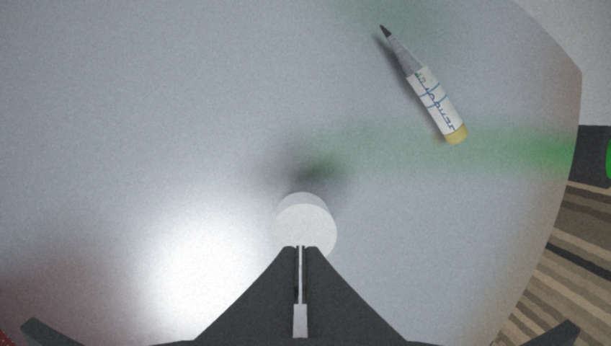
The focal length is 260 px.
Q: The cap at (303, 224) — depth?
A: Approx. 14.8 centimetres.
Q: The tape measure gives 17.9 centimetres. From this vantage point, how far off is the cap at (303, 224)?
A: 17.9 centimetres.
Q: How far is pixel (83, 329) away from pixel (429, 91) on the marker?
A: Approx. 51.9 centimetres.
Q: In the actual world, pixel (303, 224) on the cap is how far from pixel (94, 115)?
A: Approx. 23.1 centimetres.
